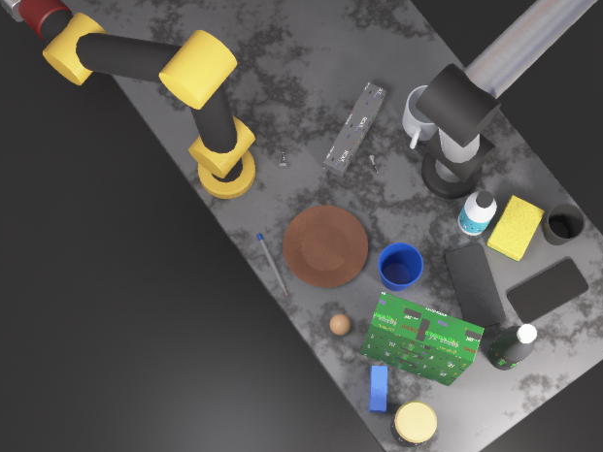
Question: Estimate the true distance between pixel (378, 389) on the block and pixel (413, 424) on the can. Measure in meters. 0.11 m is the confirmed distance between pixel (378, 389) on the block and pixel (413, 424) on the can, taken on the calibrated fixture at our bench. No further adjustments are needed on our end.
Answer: 0.11 m

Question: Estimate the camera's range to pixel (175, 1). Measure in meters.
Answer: 2.28 m

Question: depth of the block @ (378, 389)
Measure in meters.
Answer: 2.03 m

